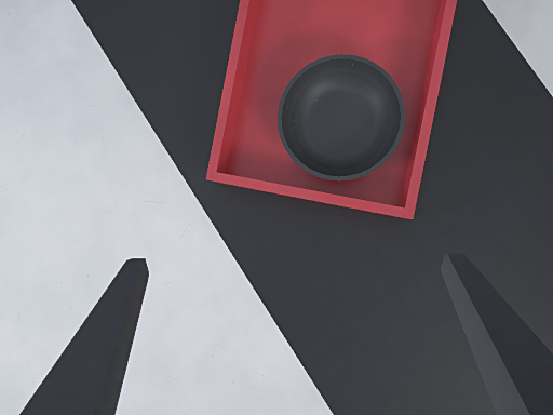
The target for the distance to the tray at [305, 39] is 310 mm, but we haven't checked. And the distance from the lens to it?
328 mm
